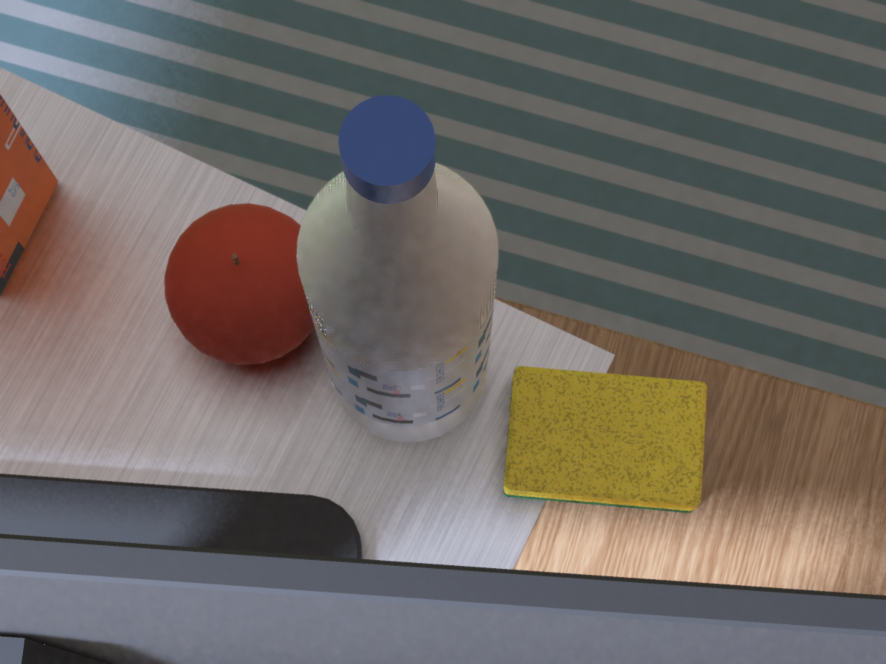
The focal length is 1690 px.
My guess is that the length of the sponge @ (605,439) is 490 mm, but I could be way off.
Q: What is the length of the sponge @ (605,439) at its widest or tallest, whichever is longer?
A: 90 mm
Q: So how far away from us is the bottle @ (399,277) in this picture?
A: 592 mm
